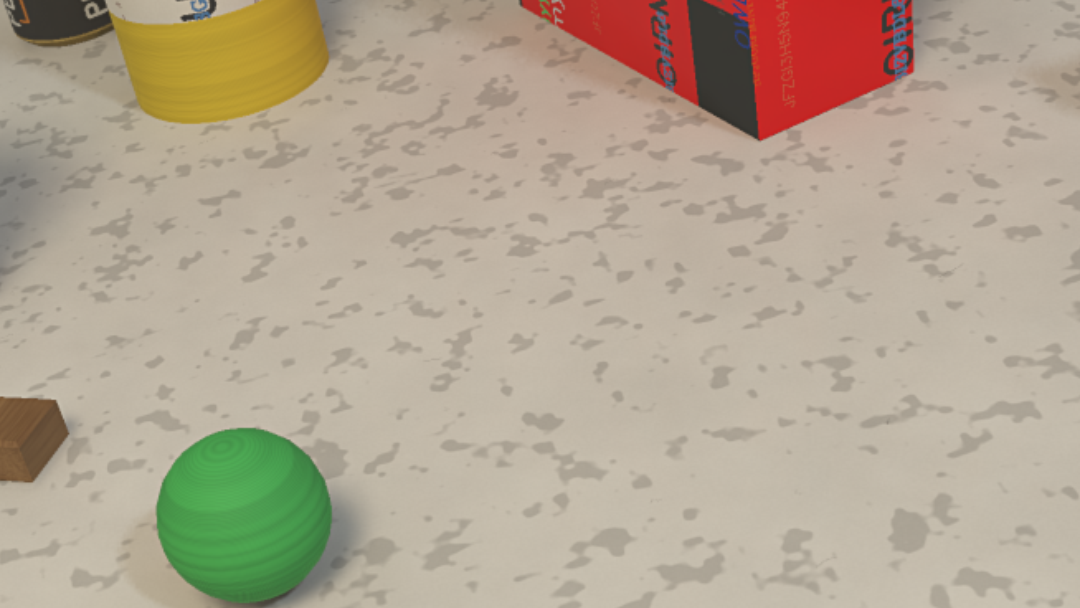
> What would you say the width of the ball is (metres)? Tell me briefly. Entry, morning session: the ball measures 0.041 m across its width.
0.041m
